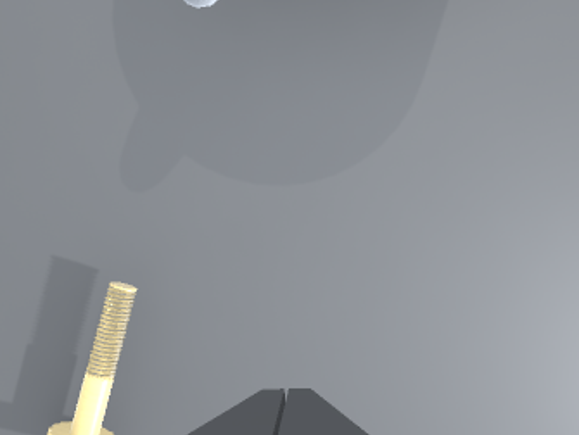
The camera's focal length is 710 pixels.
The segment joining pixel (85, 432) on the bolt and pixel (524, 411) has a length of 5 inches.
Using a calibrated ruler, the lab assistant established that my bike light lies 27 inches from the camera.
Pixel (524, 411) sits 9 inches from the camera.
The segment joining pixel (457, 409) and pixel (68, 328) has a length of 5 inches.
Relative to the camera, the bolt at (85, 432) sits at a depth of 8 inches.
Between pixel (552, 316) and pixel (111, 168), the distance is 6 inches.
